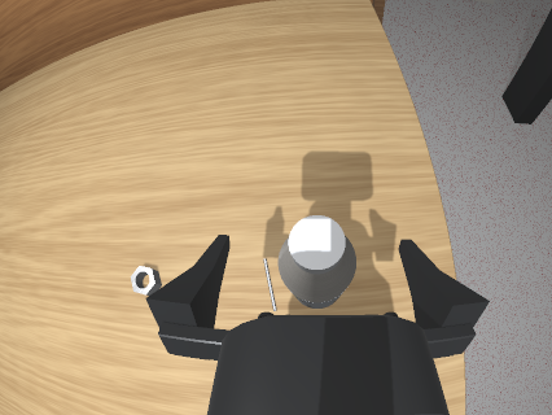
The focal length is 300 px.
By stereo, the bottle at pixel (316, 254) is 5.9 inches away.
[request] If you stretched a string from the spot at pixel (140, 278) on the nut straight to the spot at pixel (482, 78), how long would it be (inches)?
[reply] 86.7 inches
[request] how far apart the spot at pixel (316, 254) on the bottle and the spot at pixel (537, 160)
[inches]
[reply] 75.6 inches
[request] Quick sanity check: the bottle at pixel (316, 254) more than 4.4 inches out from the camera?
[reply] Yes
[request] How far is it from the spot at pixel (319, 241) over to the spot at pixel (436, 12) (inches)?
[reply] 107.9 inches
